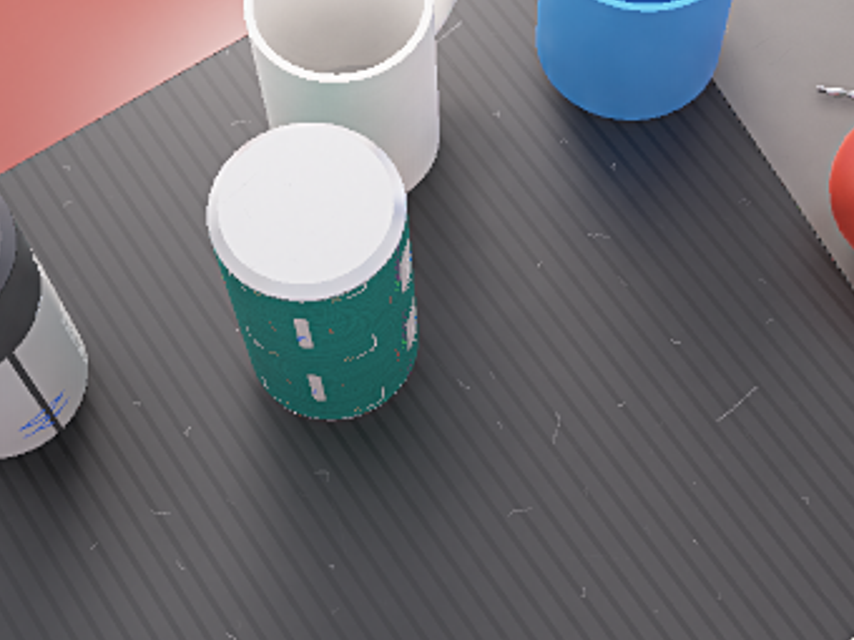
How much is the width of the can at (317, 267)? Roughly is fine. 0.06 metres.
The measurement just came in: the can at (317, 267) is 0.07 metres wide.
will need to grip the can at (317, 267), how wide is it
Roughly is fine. 0.07 metres.
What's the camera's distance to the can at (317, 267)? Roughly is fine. 0.62 metres.
